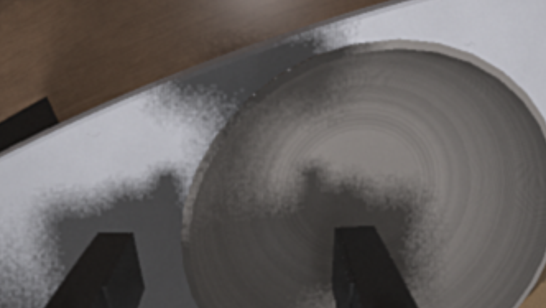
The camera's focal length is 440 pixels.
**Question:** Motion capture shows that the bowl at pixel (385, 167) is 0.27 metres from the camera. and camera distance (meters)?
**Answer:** 0.27 metres

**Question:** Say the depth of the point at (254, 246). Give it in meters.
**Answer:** 0.265 metres

